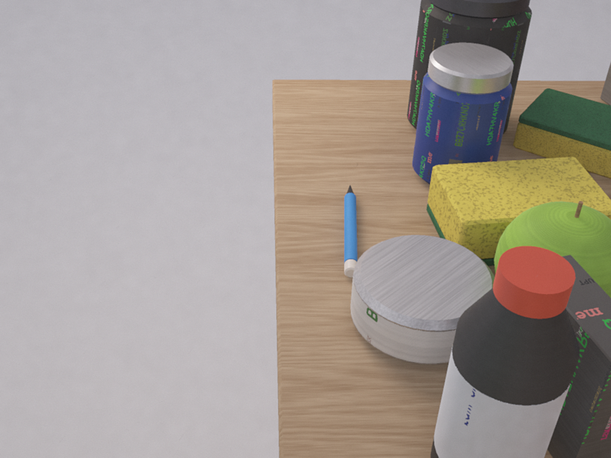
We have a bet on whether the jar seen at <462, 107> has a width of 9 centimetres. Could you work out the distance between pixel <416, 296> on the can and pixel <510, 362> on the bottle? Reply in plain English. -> Measured in 3D, the distance from pixel <416, 296> on the can to pixel <510, 362> on the bottle is 12.5 centimetres.
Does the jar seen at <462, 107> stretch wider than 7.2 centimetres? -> No.
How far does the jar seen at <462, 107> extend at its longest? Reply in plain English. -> The overall length of the jar seen at <462, 107> works out to 8.9 centimetres.
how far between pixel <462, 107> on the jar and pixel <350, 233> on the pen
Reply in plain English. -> Measured point to point, pixel <462, 107> on the jar and pixel <350, 233> on the pen are 12 centimetres apart.
